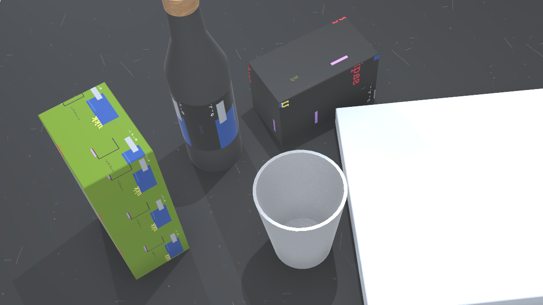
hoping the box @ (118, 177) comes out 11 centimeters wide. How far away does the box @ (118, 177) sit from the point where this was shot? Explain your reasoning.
Physical span ≈ 6.2 cm
Edges: (86, 197), (155, 157)
Apparent span = sqrt((155 - 86)^2 + (197 - 157)^2) = 80 px
Focal length ≈ 680 px
Distance = focal length * physical span / apparent span = 680 * 6.2 / 80 = 52.7 cm
